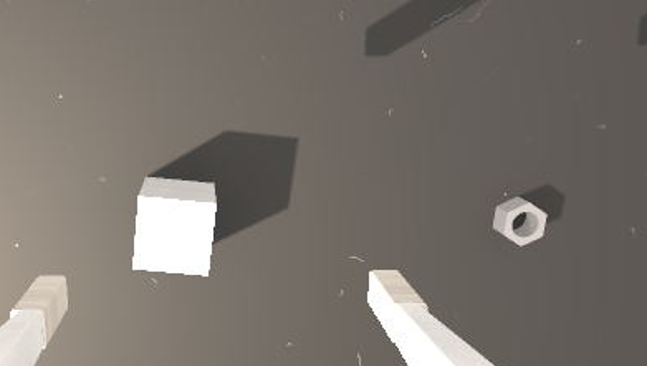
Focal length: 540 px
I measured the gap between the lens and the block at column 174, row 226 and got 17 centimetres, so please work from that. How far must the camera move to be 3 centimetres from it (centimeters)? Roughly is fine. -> 14
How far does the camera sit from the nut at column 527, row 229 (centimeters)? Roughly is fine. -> 22
